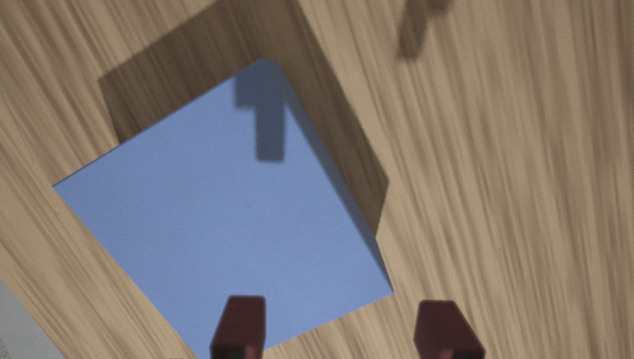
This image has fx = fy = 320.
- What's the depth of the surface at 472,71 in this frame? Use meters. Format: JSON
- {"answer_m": 0.161}
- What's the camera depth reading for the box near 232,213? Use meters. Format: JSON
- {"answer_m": 0.13}
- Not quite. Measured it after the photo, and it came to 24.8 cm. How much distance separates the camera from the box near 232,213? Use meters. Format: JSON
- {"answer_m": 0.248}
